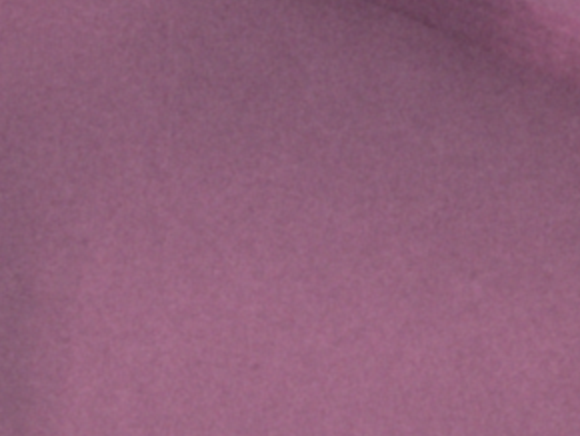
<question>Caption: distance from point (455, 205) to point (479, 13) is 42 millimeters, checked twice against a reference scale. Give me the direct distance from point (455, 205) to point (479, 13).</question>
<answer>42 millimeters</answer>
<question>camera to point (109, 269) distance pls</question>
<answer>184 millimeters</answer>
